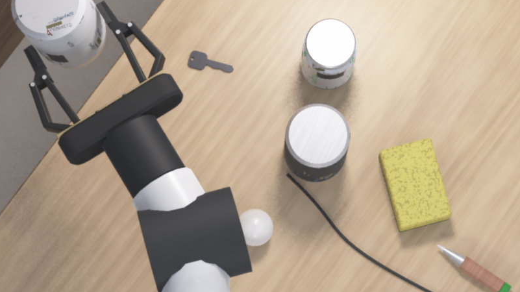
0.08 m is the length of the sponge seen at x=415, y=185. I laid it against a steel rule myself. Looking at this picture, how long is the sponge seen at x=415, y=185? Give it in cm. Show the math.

Physical size = 8.0 cm (your figure)
No estimate is needed, so the answer is 8.0 cm.
